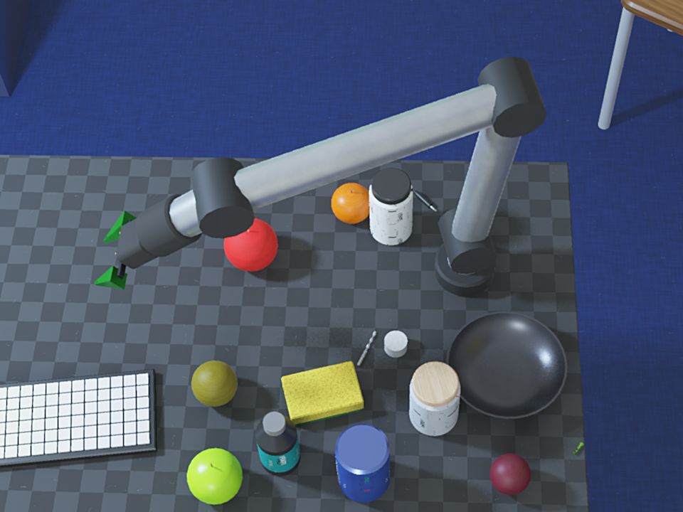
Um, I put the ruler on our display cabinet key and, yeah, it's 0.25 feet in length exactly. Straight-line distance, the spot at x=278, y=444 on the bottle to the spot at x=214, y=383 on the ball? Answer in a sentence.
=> Between the spot at x=278, y=444 on the bottle and the spot at x=214, y=383 on the ball, the distance is 0.5 feet.
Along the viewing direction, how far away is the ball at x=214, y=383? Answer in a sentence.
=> The ball at x=214, y=383 is at a depth of 6.1 feet.
